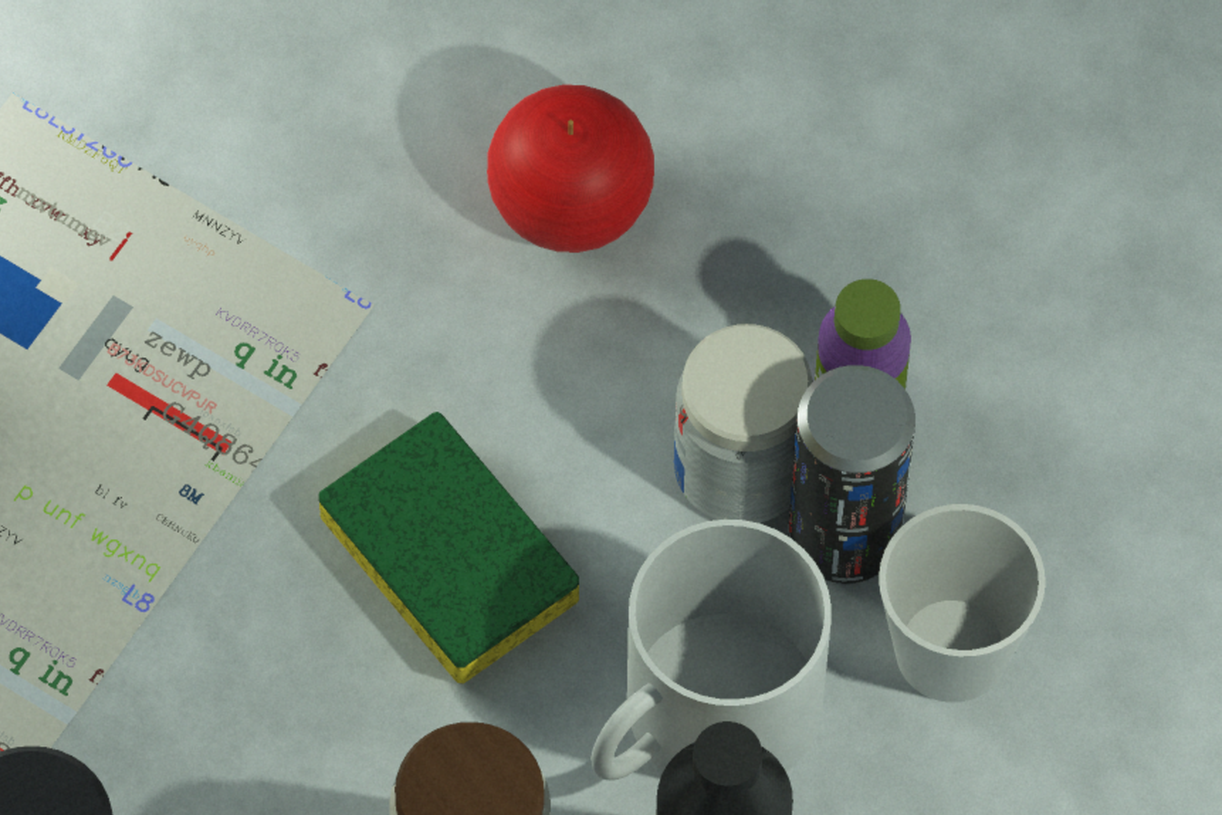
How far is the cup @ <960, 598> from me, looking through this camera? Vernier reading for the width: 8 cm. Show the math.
True size ≈ 8.0 cm (your figure)
Opposite edges: (888, 618), (1044, 581)
Size in pixels = √((1044 − 888)² + (618 − 581)²) = 160 px
Focal length ≈ 6210 px
Distance from the camera = focal length × true size / size in pixels = 6210 × 8.0 / 160 = 310.5 cm
